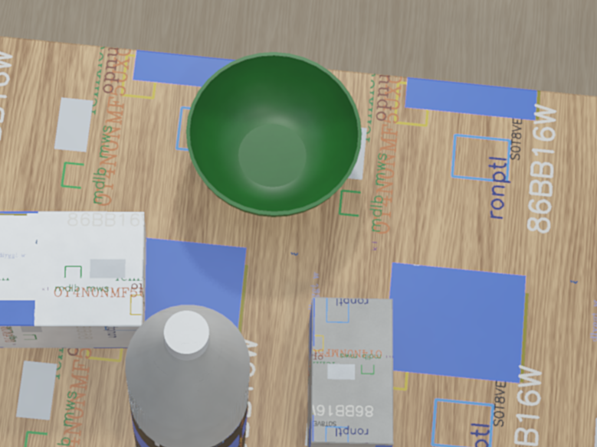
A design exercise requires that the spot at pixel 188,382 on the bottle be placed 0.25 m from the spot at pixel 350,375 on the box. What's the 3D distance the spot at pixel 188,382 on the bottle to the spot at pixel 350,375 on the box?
Going straight from the spot at pixel 188,382 on the bottle to the spot at pixel 350,375 on the box covers 0.24 m.
